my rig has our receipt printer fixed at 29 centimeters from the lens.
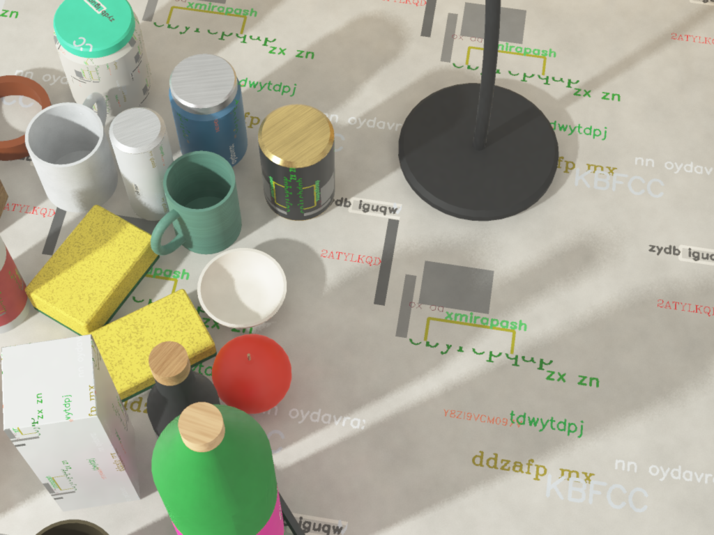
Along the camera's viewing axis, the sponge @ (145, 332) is 115 centimeters out.
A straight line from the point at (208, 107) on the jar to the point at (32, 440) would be 39 centimeters long.
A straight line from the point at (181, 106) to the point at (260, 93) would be 16 centimeters long.
